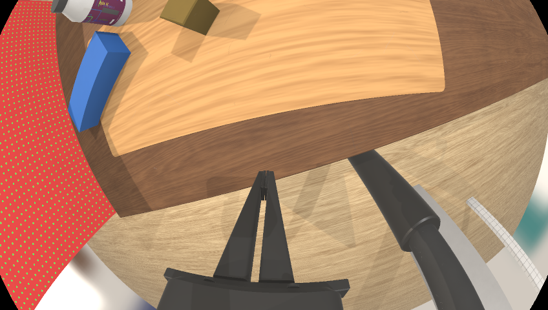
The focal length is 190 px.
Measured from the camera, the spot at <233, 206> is 1183 millimeters away.
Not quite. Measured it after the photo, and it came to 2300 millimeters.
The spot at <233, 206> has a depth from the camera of 2300 millimeters.
